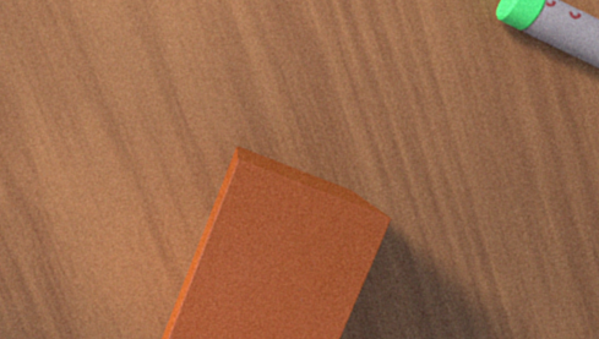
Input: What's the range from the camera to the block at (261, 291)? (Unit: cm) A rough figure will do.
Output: 16 cm
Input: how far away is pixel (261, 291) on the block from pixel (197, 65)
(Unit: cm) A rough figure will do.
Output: 9 cm
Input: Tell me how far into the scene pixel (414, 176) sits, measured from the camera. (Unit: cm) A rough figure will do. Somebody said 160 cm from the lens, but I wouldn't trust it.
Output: 22 cm
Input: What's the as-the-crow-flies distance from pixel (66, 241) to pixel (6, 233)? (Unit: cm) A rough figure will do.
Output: 2 cm
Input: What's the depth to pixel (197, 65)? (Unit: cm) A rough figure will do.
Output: 21 cm
